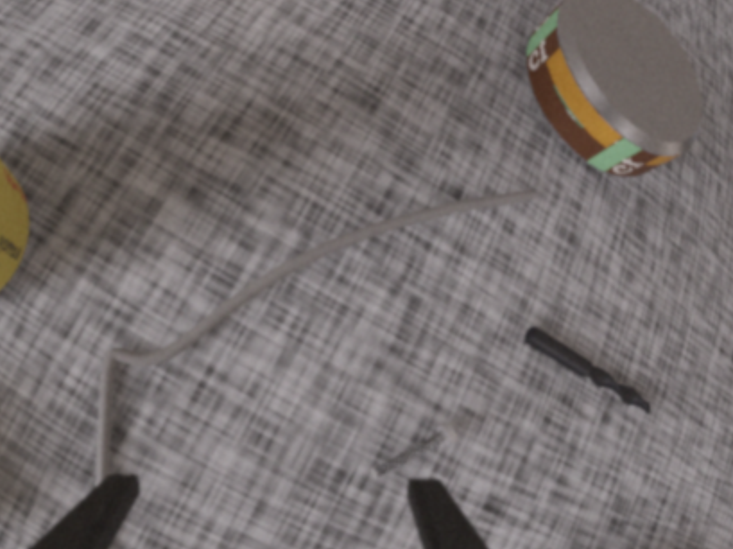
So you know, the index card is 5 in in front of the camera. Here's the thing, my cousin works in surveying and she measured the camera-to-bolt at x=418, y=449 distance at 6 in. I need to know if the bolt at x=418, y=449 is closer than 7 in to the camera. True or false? True.
